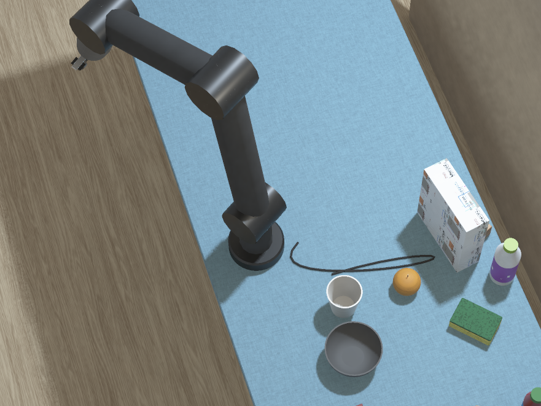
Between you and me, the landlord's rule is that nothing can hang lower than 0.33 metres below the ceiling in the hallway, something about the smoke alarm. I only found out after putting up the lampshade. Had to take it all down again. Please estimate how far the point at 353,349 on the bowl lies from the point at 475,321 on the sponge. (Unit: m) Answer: 0.27 metres
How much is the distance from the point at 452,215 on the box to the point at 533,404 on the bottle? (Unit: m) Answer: 0.42 metres
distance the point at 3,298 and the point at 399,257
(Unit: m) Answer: 1.38 metres
